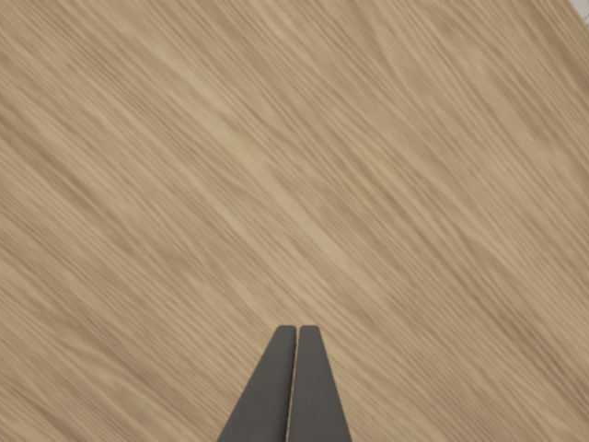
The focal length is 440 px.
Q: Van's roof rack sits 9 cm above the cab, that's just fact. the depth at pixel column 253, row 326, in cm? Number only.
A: 22.5
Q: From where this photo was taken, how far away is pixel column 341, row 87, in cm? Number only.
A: 19.4
